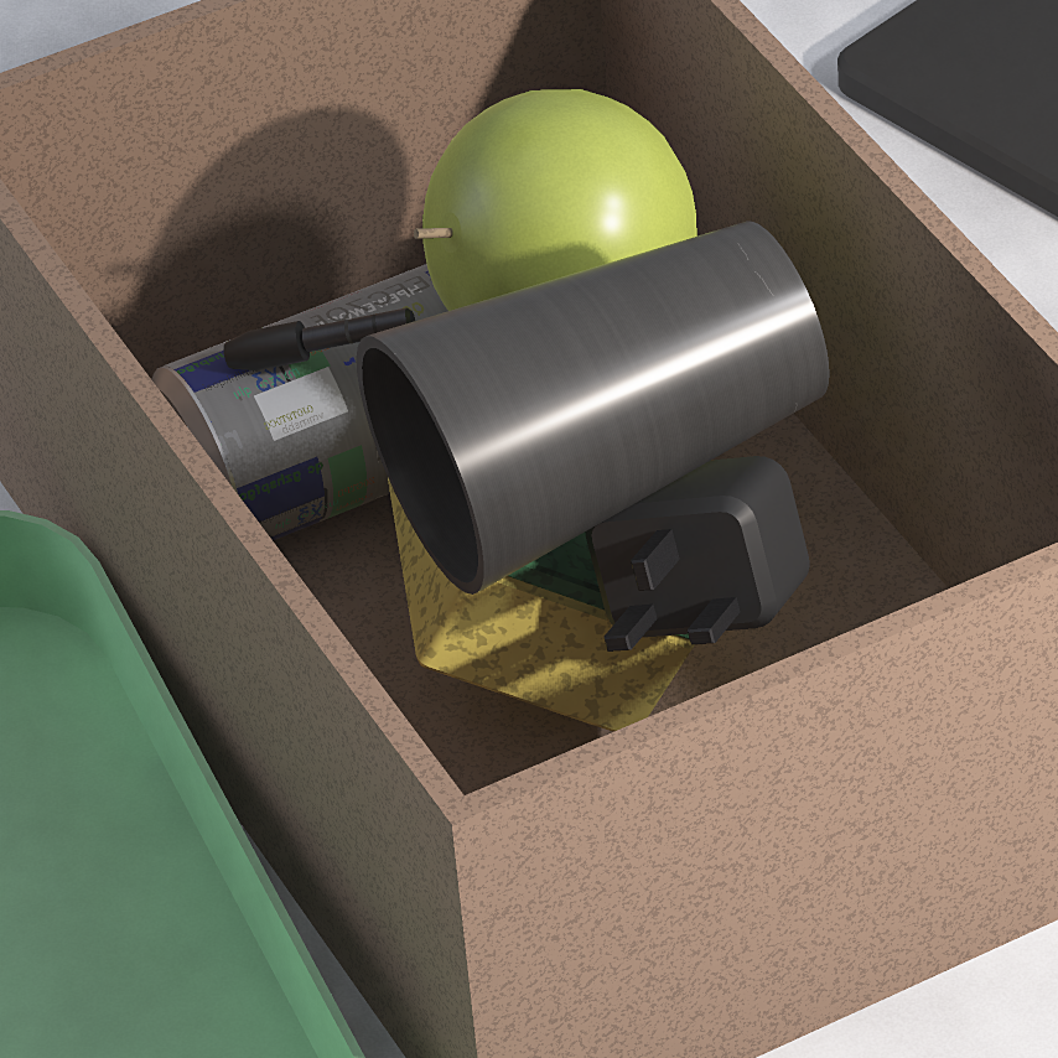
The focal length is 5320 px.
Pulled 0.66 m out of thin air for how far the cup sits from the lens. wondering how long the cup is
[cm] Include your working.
Depth ≈ 127.7 cm
Edge pixels: (389, 480), (798, 275)
Span in the image = √((798 - 389)² + (480 - 275)²) = 457 px
Real span = depth · span in the image / focal length = 127.7 · 457 / 5320 = 11.0 cm
